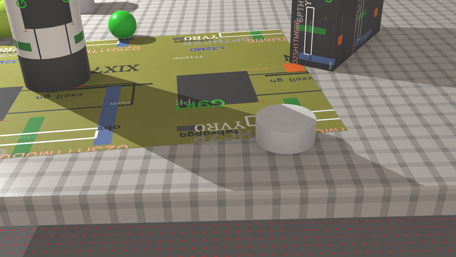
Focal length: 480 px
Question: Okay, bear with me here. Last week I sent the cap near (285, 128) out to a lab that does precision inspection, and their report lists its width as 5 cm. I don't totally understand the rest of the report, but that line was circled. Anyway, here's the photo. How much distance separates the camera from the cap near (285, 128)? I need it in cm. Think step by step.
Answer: True span = 5.0 cm, as given
Endpoints: (256, 128), (315, 129)
Span in pixels = √((315 - 256)² + (129 - 128)²) = 59 px
Distance = focal length × true span / span in pixels = 480 × 5.0 / 59 = 40.7 cm
